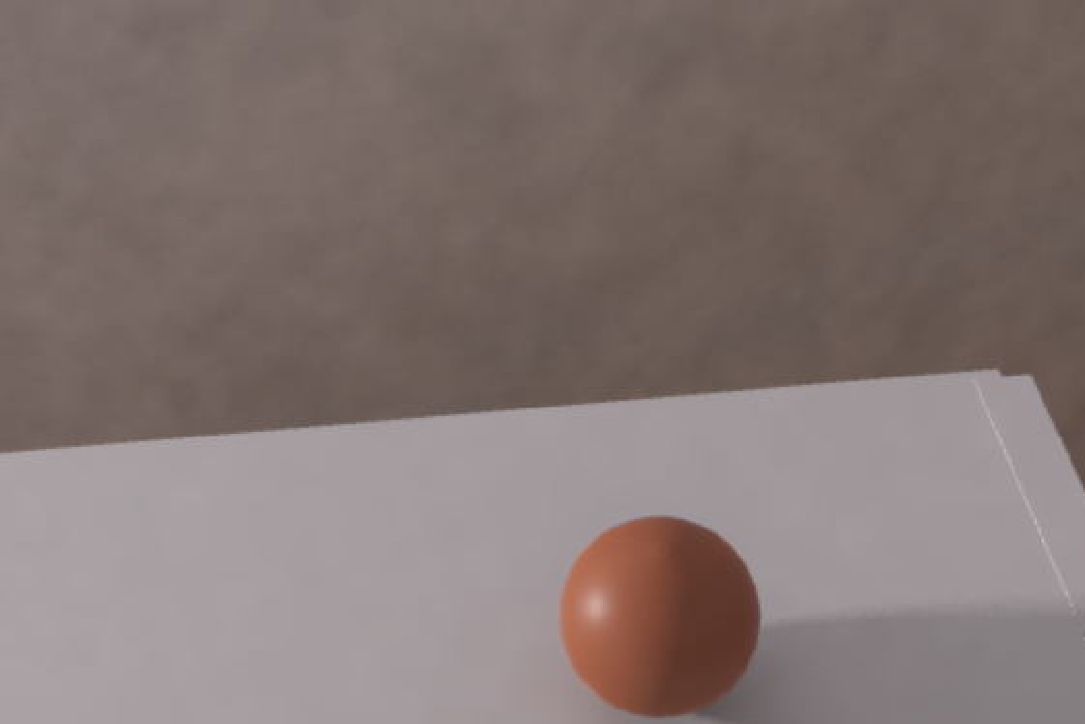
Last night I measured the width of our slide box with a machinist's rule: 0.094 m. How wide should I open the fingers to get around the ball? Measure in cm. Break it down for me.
Distance ≈ 36.3 cm
Opposite edges: (589, 545), (730, 686)
Span in pixels = √((730 - 589)² + (686 - 545)²) = 199 px
Focal length ≈ 1750 px
Real span = distance · span in pixels / focal length = 36.3 · 199 / 1750 = 4.1 cm
